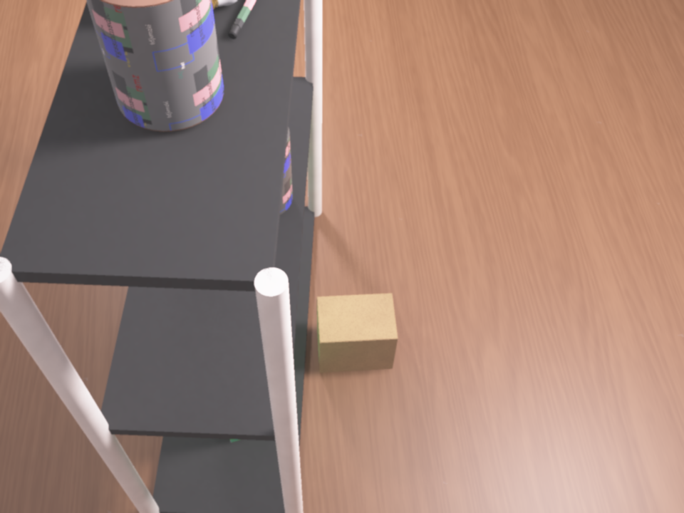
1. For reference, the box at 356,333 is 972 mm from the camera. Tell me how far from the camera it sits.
972 mm.
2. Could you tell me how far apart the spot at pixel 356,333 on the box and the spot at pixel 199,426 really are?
316 mm.
